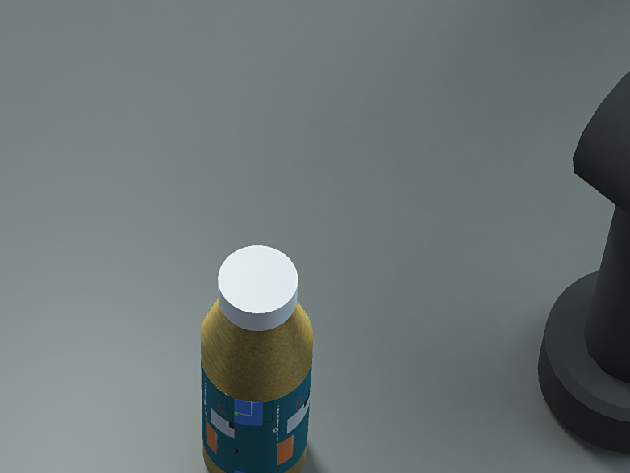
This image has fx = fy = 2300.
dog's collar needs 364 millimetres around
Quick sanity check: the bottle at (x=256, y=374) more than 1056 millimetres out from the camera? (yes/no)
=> No.
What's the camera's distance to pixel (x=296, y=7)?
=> About 1114 millimetres from the camera.
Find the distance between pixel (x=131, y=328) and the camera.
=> Approximately 1012 millimetres.
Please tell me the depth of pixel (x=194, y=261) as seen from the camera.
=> Around 1032 millimetres.
